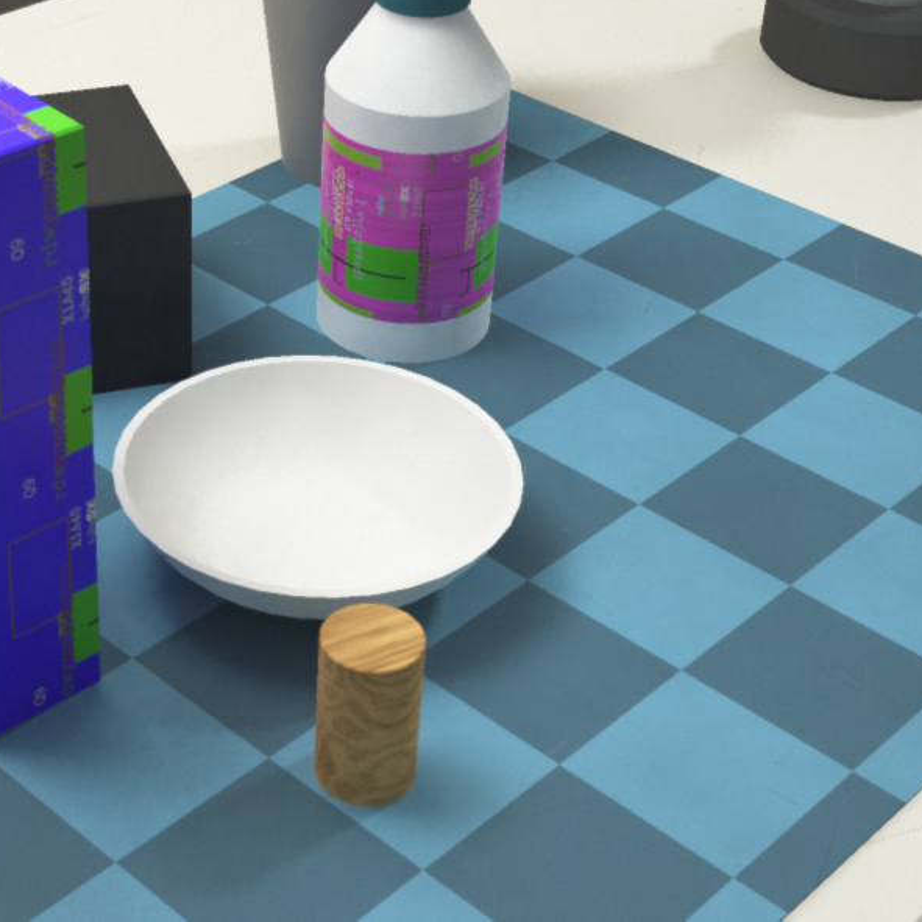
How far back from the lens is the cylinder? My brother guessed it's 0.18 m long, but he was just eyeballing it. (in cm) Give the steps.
True size ≈ 5.0 cm
Edge pixels: (365, 806), (374, 605)
Apparent size = √((374 - 365)² + (806 - 605)²) = 201 px
Focal length ≈ 2090 px
Distance from the camera = focal length · true size / apparent size = 2090 · 5.0 / 201 = 52.0 cm
